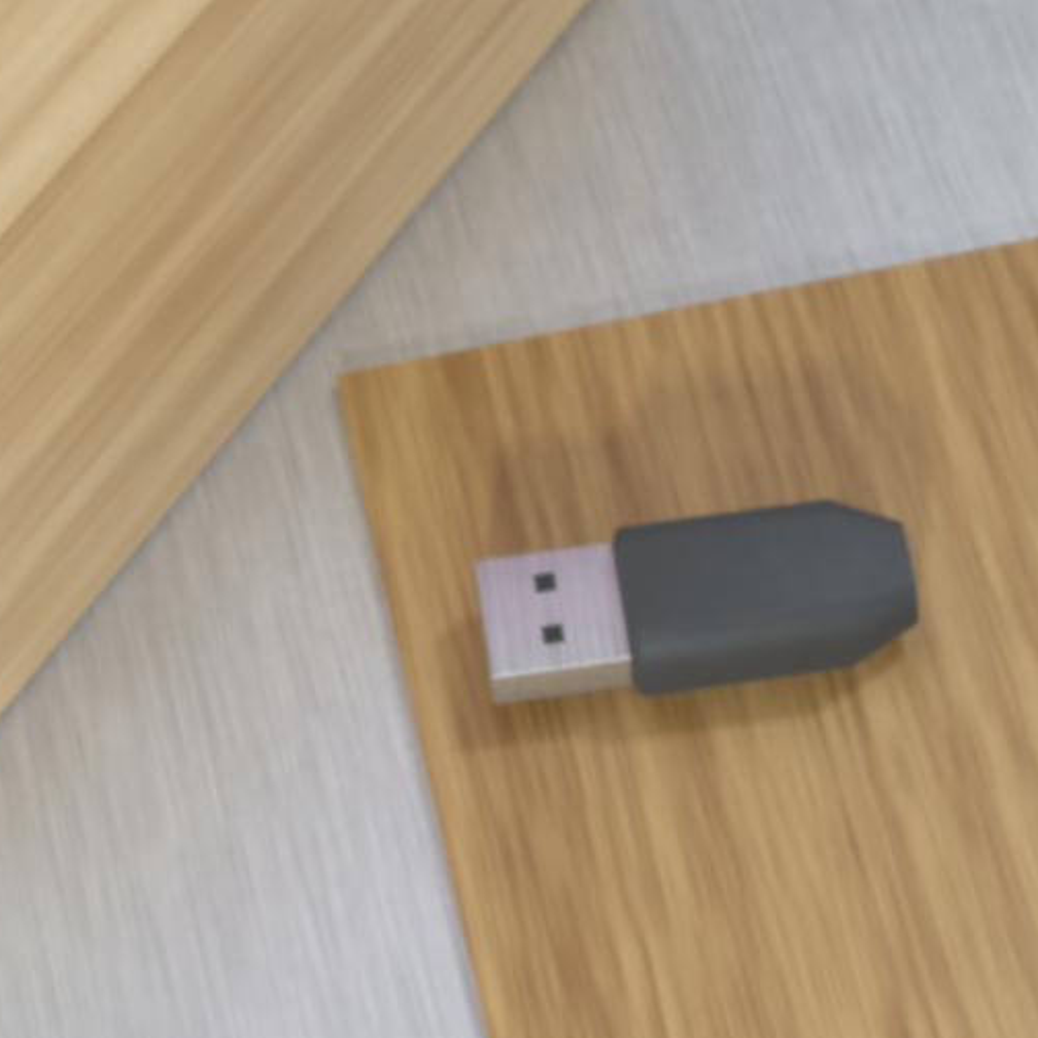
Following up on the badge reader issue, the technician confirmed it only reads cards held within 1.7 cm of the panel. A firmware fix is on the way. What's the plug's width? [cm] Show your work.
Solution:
Distance: about 35.5 cm
Opposite edges: (686, 517), (710, 686)
Size in pixels = sqrt((710 - 686)^2 + (686 - 517)^2) = 171 px
Focal length: about 4200 px
Physical size = distance * size in pixels / focal length = 35.5 * 171 / 4200 = 1.4 cm
